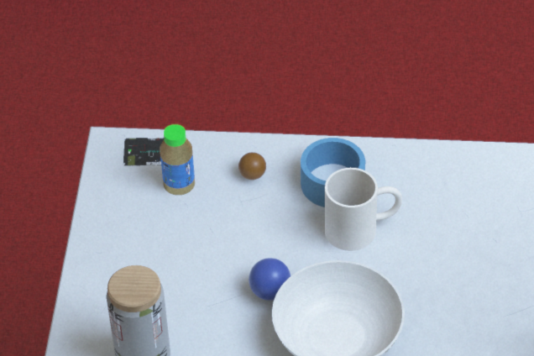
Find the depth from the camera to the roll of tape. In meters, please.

2.35 m

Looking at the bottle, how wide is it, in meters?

0.04 m

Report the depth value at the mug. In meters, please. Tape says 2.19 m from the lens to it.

2.19 m

